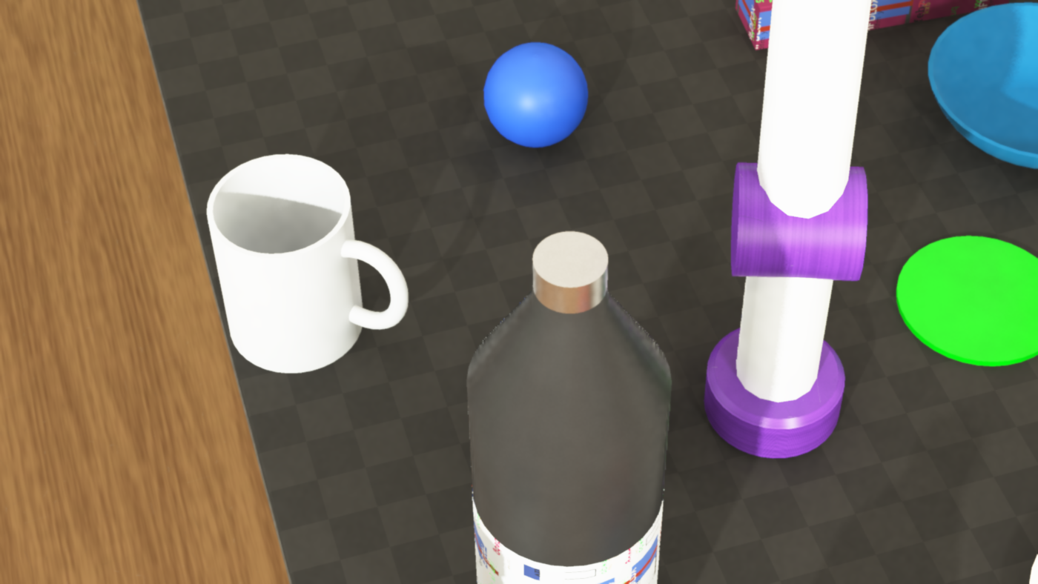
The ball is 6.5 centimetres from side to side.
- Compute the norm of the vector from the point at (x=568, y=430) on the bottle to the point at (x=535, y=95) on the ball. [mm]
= 445
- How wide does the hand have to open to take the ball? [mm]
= 65
